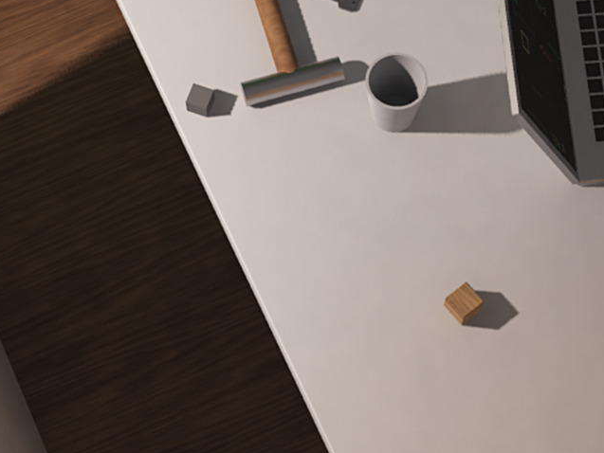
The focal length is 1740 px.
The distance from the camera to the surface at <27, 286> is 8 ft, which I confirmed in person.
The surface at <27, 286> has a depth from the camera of 8 ft.
